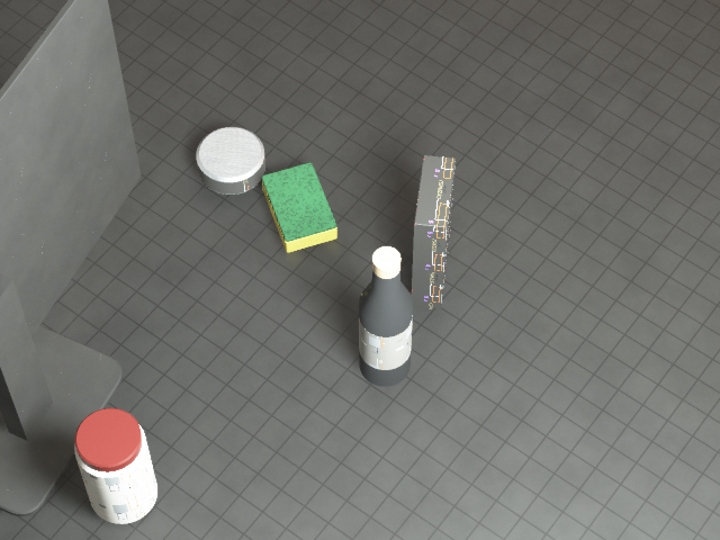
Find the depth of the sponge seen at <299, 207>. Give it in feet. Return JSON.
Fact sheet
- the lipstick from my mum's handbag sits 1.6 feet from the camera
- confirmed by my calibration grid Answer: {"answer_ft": 7}
